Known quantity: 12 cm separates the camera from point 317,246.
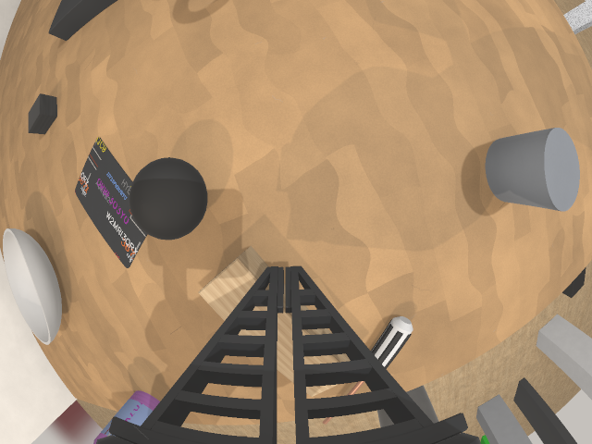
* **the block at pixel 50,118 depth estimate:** 12 cm.
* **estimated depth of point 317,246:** 12 cm.
